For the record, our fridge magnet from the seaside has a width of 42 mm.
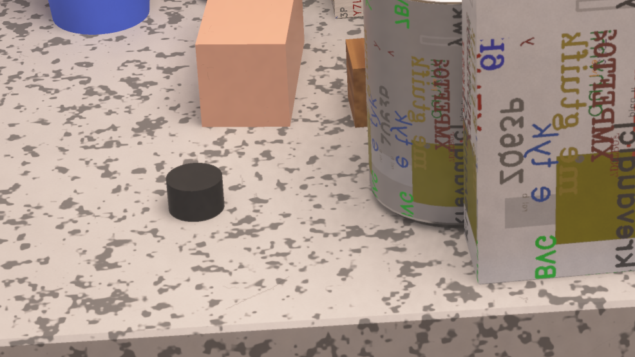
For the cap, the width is 23 mm.
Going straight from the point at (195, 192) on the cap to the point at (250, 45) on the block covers 88 mm.
